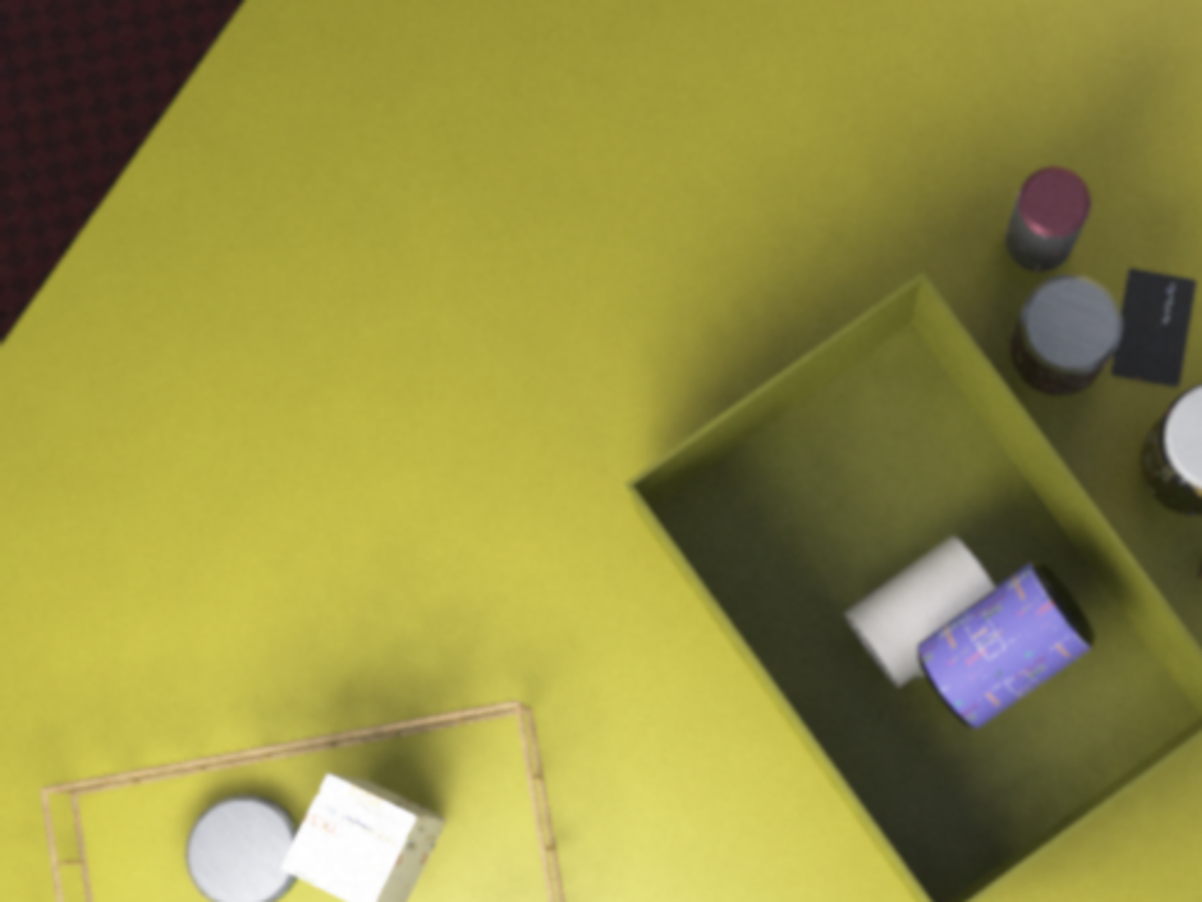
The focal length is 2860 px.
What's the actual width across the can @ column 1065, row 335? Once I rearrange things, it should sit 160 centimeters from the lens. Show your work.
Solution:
Depth ≈ 208.8 cm
Edges: (1021, 313), (1109, 357)
Span in the image = √((1109 - 1021)² + (357 - 313)²) = 98 px
Actual span = depth · span in the image / focal length = 208.8 · 98 / 2860 = 7.2 cm
